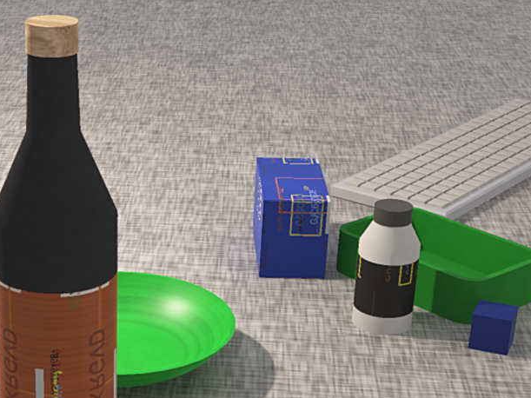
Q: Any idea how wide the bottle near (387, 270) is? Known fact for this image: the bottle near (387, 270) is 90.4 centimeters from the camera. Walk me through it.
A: Depth ≈ 90.4 cm (as stated)
Edges: (357, 263), (417, 269)
Apparent size = √((417 - 357)² + (269 - 263)²) = 60 px
Focal length ≈ 1280 px
Physical size = depth × apparent size / focal length = 90.4 × 60 / 1280 = 4.2 cm
